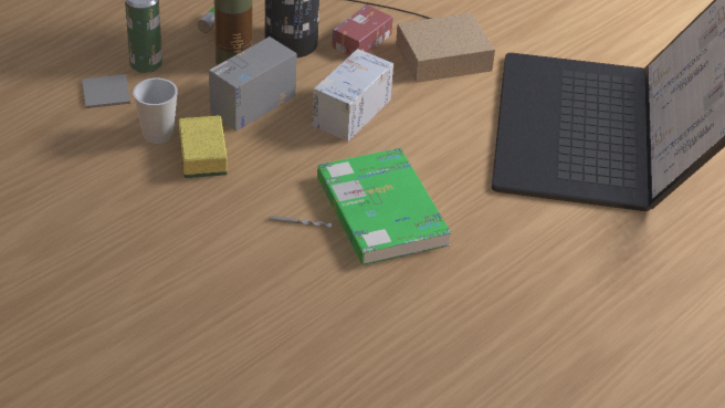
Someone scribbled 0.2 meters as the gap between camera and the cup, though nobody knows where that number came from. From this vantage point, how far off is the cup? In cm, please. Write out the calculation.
Actual size ≈ 5.5 cm
Opposite edges: (137, 111), (175, 111)
Size in the image = 175 − 137 = 38 px
Focal length ≈ 1370 px
Distance = focal length × actual size ÷ size in the image = 1370 × 5.5 ÷ 38 = 198.3 cm
